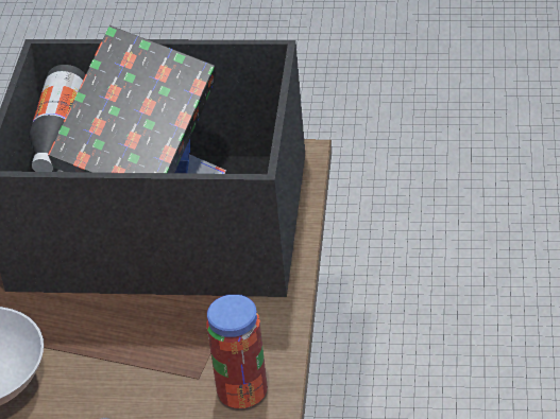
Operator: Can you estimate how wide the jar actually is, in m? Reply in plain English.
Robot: Looks like 0.06 metres.
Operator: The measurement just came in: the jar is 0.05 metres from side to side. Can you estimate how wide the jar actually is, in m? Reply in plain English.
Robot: 0.05 metres
